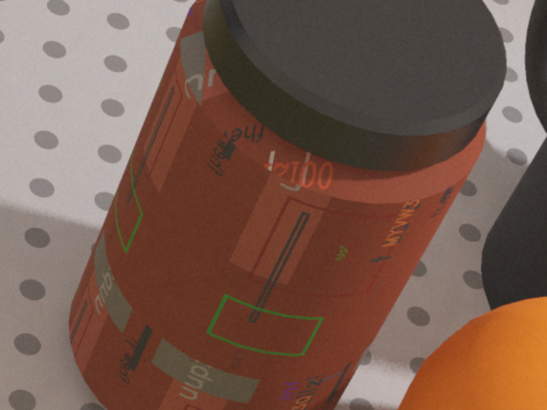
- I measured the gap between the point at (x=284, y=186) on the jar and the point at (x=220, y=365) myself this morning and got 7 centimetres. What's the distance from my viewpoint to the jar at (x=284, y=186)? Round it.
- 52 centimetres
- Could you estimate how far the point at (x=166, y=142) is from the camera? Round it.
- 54 centimetres
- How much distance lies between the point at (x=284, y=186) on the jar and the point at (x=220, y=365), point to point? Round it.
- 7 centimetres
